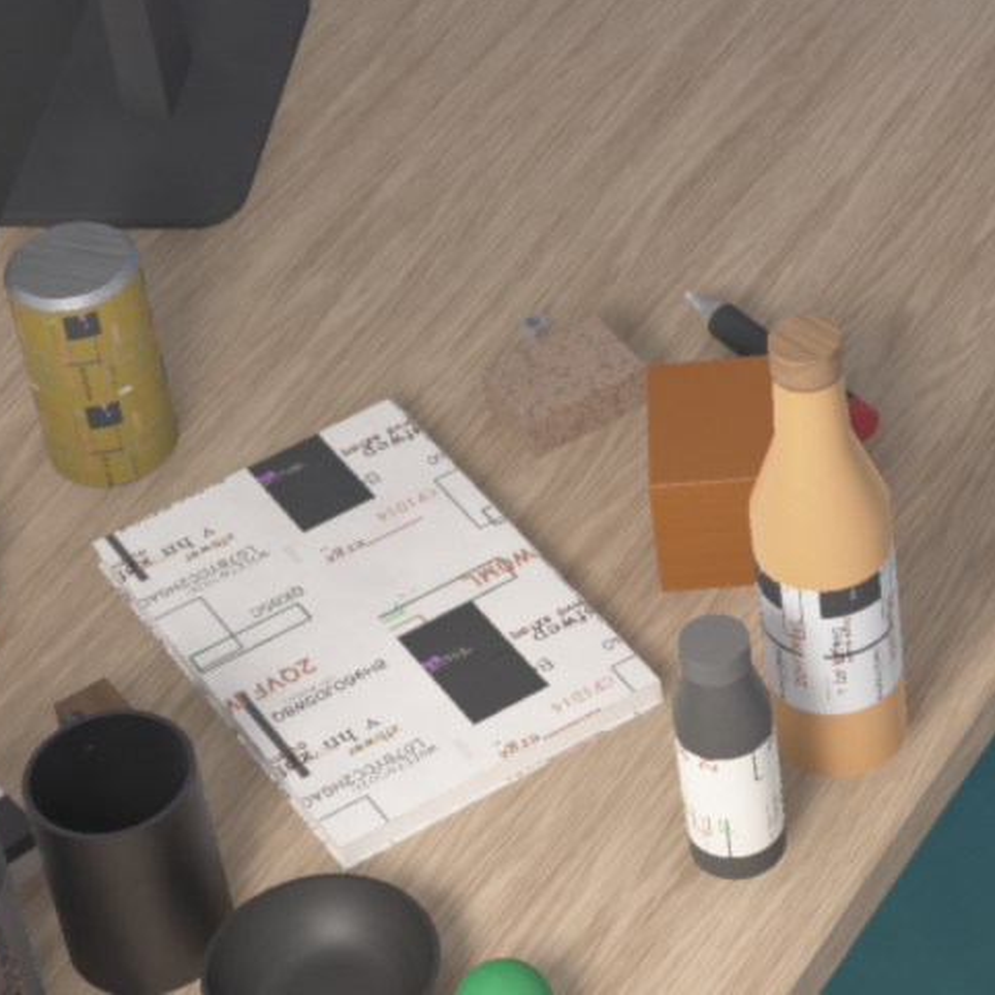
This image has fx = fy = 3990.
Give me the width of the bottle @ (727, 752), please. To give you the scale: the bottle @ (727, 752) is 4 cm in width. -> 4 cm.
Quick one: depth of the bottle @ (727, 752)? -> 164 cm.
